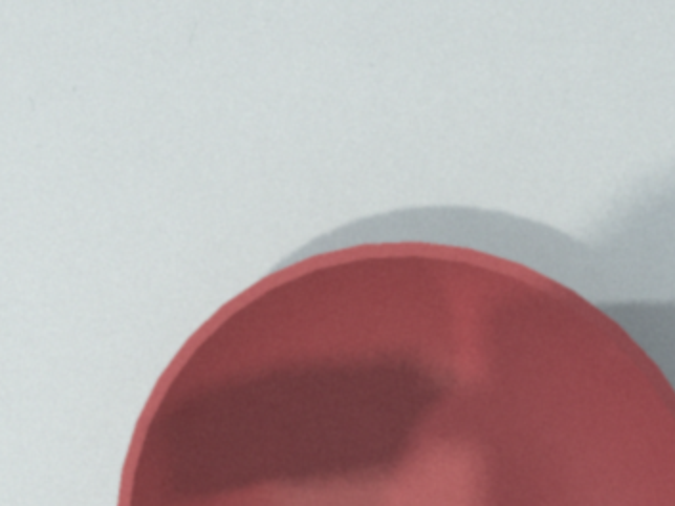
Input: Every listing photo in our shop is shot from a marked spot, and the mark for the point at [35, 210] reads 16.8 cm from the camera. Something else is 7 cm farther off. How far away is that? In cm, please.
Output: That would be 23.8 cm.
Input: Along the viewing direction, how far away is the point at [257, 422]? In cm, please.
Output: That's 14.9 cm.
